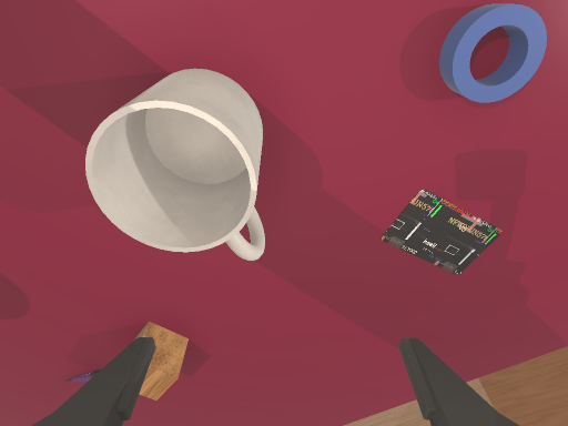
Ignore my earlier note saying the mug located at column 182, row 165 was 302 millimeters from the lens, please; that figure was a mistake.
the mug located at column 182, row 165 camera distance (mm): 246
